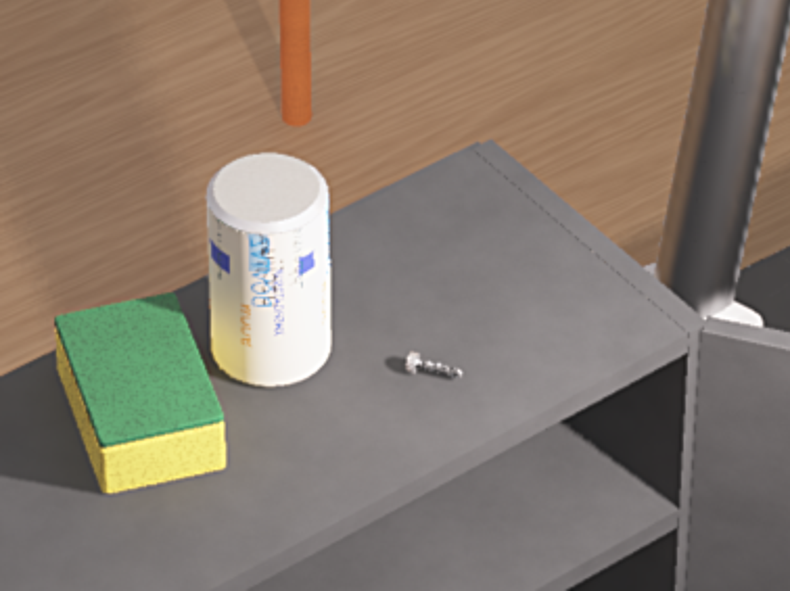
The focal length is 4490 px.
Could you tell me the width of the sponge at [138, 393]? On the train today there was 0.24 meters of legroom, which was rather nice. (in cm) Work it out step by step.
Distance from the camera ≈ 245.8 cm
Edge pixels: (73, 414), (204, 370)
Span in the image = √((204 - 73)² + (414 - 370)²) = 138 px
Real span = distance from the camera · span in the image / focal length = 245.8 · 138 / 4490 = 7.6 cm
